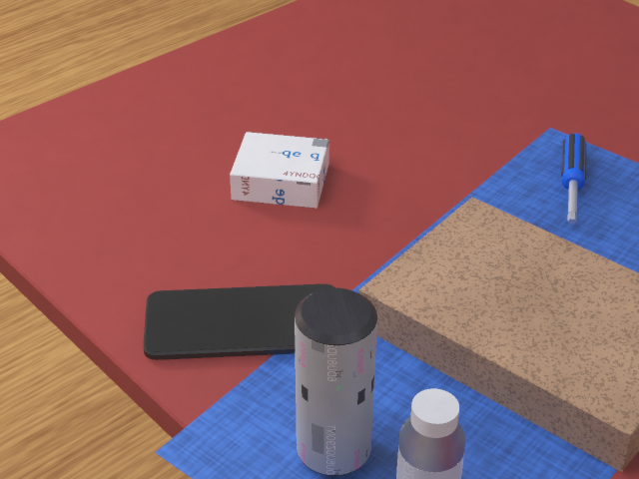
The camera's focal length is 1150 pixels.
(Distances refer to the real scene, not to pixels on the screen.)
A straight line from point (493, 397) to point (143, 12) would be 247.7 cm long.
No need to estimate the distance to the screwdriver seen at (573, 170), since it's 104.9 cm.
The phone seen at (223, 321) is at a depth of 90.8 cm.
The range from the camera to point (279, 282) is 95.8 cm.
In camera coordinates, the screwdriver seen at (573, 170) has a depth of 104.9 cm.
